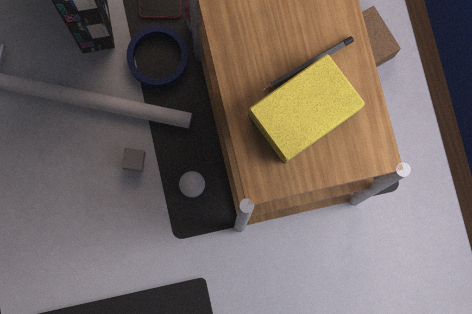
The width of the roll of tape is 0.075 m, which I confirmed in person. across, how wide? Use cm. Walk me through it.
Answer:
Physical span = 7.5 cm, as given
So the width is 7.5 cm.
